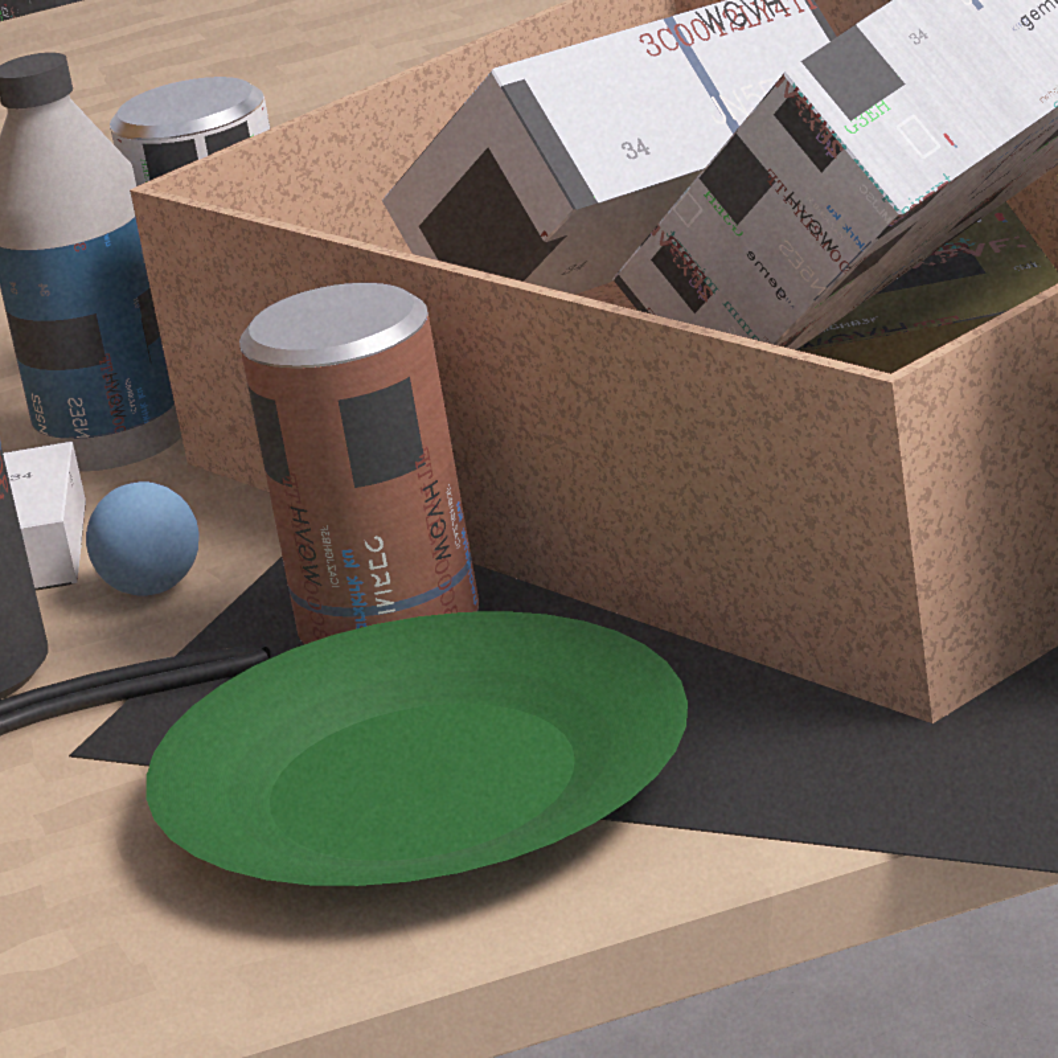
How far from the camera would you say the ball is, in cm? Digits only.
128.8
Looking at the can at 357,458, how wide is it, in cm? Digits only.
6.5
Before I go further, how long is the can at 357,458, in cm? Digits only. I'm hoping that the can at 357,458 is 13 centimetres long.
11.9
